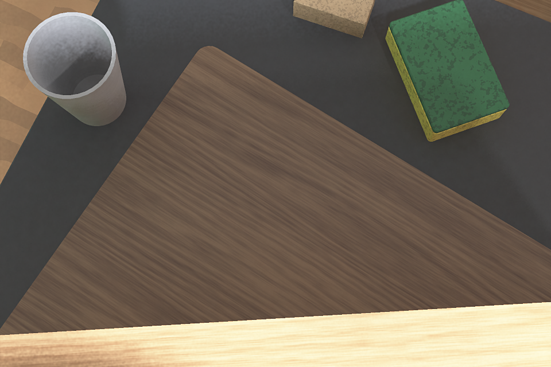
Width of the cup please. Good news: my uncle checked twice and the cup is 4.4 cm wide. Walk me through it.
Actual size = 4.4 cm (as stated)
So the width is 4.4 cm.
